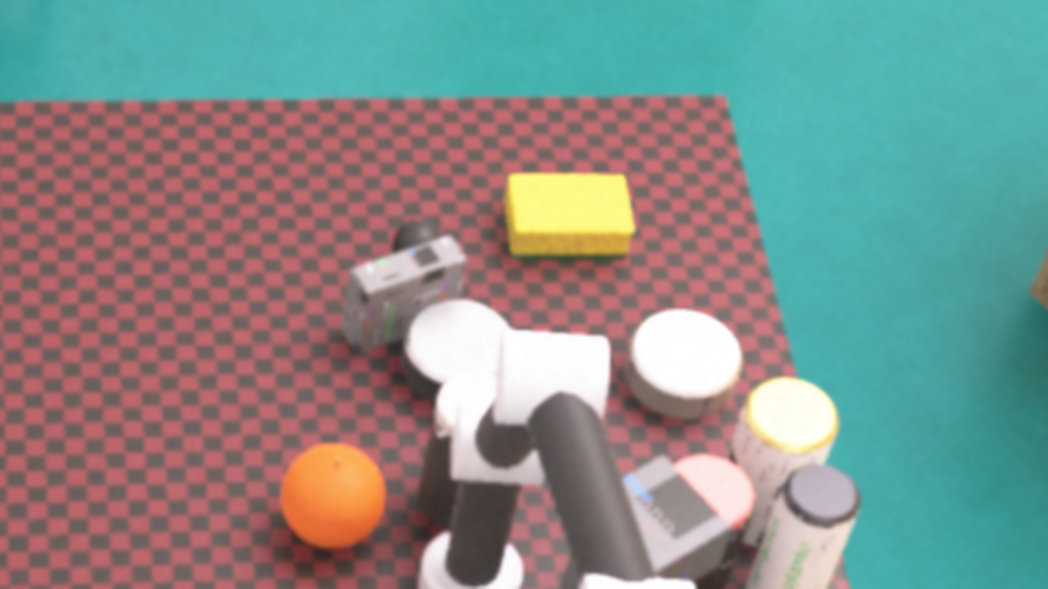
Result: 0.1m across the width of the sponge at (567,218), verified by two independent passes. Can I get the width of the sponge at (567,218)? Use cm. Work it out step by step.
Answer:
Real size ~ 10.0 cm (from the question)
Answer: 10.0 cm
